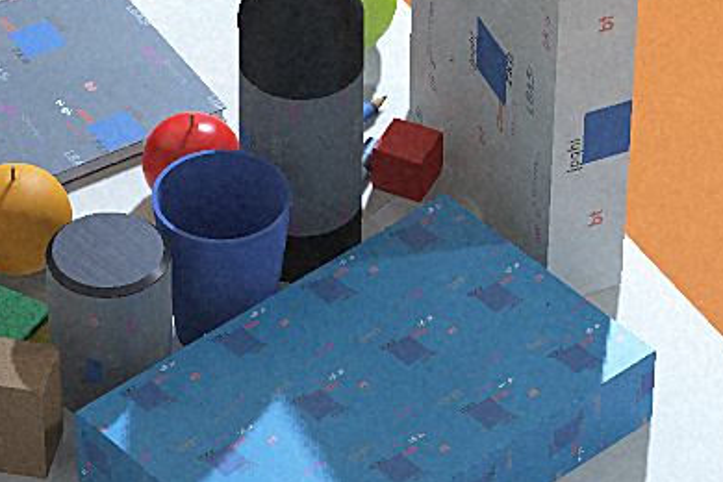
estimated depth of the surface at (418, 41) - 3.2 metres
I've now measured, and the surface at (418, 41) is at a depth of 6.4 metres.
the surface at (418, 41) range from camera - 6.4 metres
